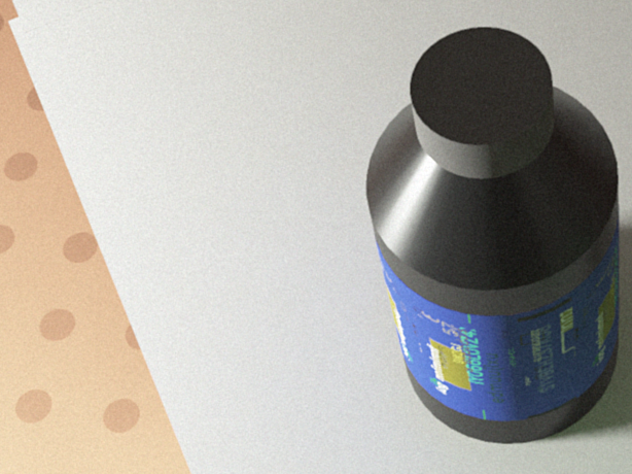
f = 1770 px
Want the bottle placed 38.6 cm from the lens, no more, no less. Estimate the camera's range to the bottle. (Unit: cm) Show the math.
Real size: about 5.5 cm
Edge pixels: (375, 235), (618, 235)
Apparent size = 618 - 375 = 243 px
Depth = focal length * real size / apparent size = 1770 * 5.5 / 243 = 40.1 cm
